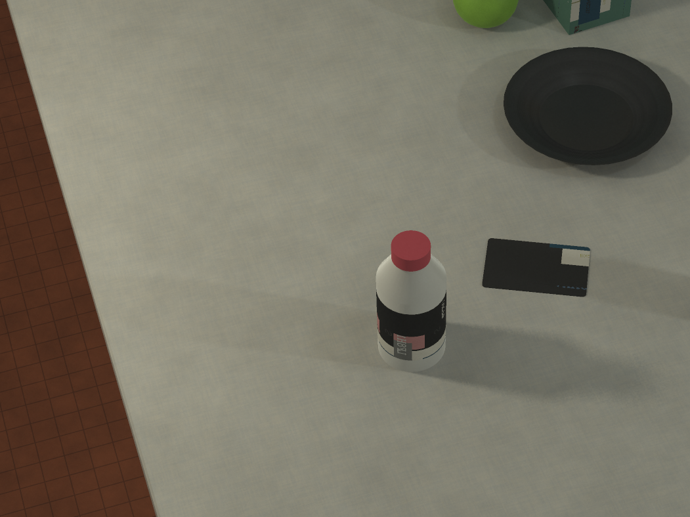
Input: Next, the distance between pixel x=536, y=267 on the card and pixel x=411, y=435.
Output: 0.7 feet.
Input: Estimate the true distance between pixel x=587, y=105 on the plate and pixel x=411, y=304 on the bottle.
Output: 1.1 feet.
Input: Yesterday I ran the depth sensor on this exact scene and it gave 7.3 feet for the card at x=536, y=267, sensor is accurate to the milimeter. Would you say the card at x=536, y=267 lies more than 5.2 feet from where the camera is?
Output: Yes.
